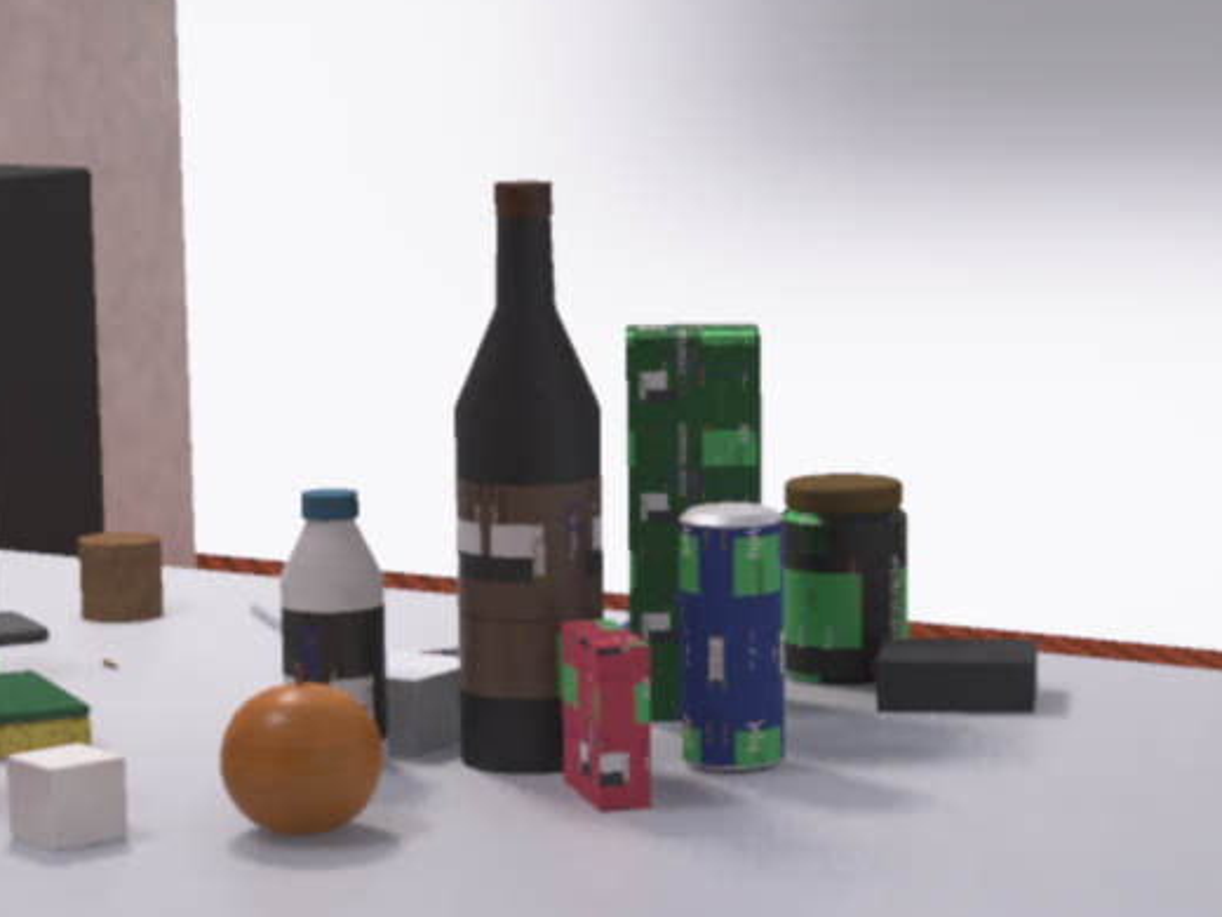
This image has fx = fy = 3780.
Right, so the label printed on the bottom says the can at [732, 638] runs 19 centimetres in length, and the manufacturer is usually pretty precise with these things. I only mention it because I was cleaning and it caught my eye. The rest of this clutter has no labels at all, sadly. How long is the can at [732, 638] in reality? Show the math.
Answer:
Actual span ≈ 19.0 cm (from the question)
Answer: 19.0 cm
